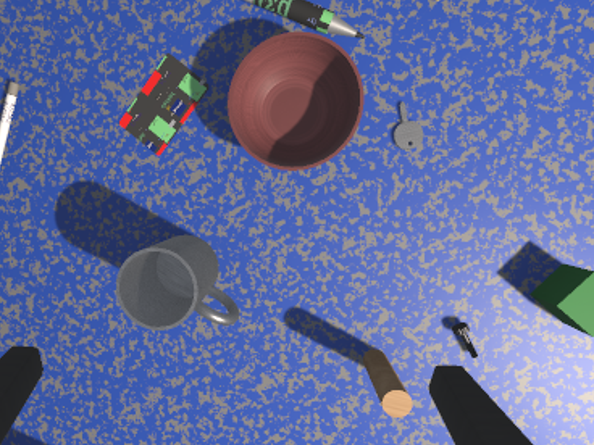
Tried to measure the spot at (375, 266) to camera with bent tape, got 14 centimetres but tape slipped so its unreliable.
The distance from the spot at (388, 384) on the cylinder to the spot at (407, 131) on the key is 23 centimetres.
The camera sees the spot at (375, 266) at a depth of 41 centimetres.
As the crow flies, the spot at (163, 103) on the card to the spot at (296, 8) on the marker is 15 centimetres.
